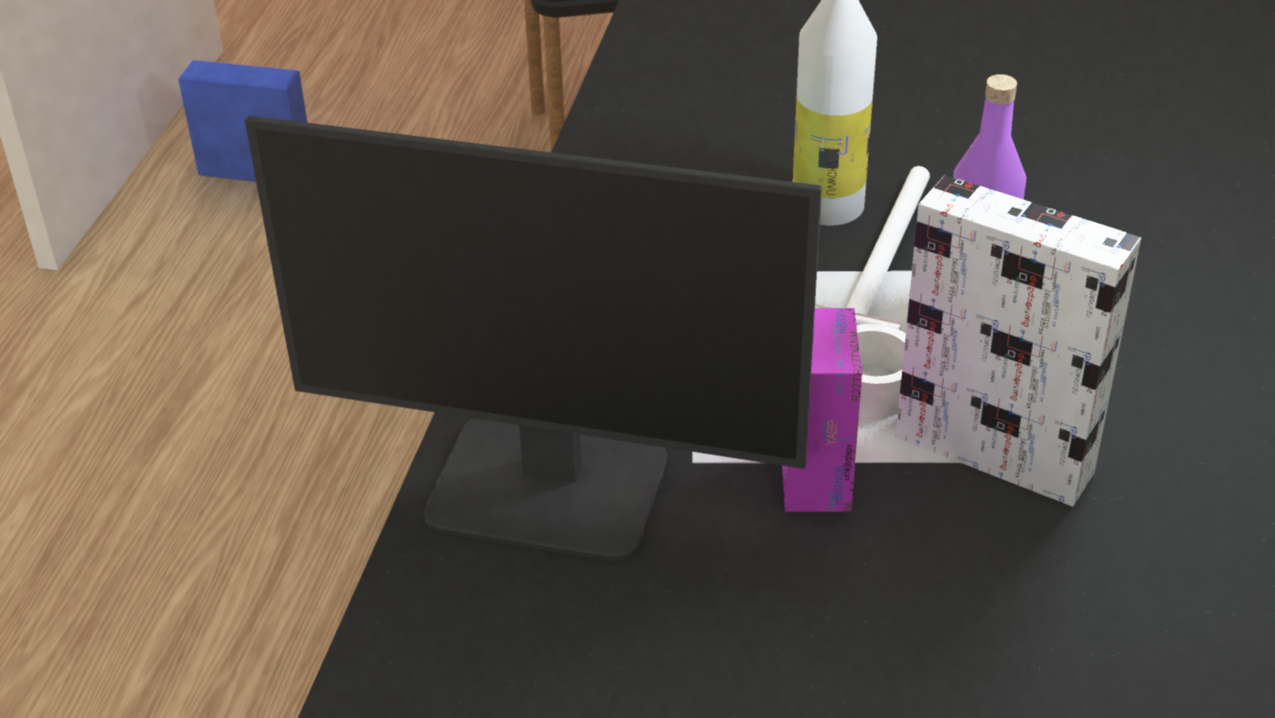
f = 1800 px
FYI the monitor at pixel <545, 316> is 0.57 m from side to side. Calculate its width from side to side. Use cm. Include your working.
True span = 57.0 cm (given)
So the width is 57.0 cm.
